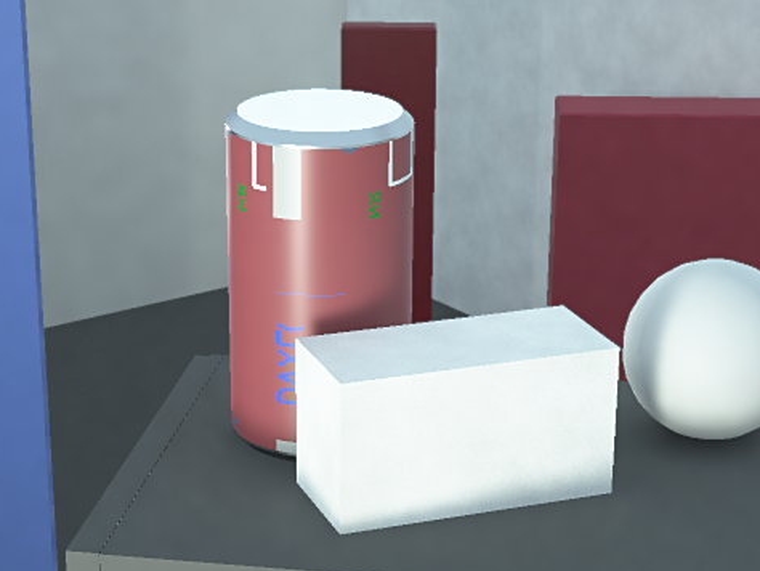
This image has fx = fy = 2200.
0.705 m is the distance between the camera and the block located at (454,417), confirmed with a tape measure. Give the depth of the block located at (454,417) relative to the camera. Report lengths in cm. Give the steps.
Depth = 70.5 cm (your figure)
There's nothing to calculate: the depth is 70.5 cm.
